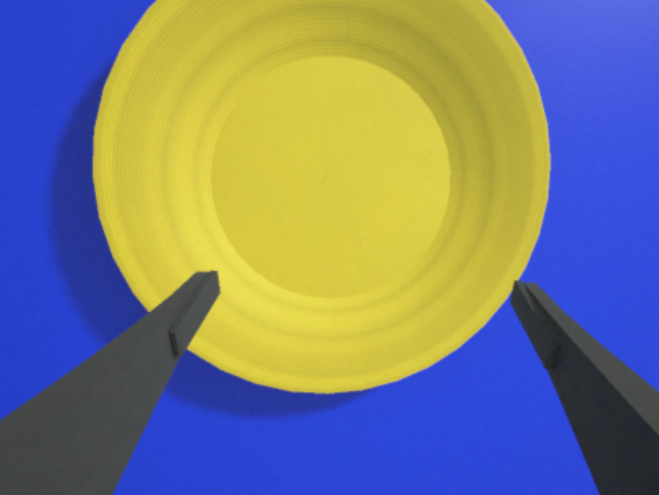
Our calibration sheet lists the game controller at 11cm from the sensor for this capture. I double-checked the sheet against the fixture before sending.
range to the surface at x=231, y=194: 22cm
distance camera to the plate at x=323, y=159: 22cm
